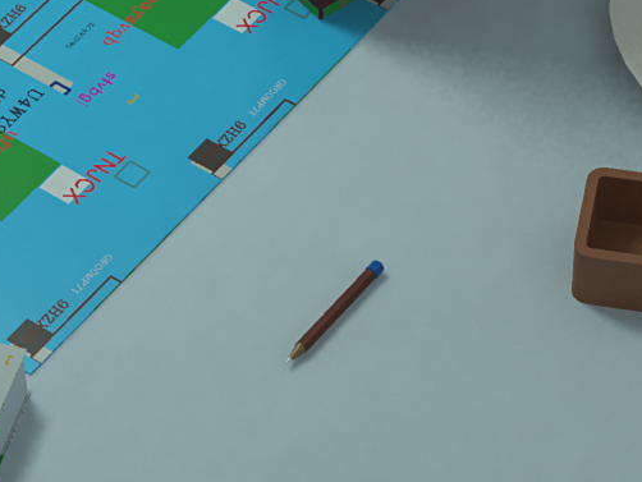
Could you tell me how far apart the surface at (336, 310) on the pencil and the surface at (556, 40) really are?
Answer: 0.24 m.
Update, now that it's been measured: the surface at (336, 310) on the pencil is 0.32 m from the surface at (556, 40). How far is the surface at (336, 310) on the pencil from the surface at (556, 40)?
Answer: 0.32 m.
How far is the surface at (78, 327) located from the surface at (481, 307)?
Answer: 0.29 m.
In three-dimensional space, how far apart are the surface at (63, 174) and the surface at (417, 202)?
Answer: 0.26 m.
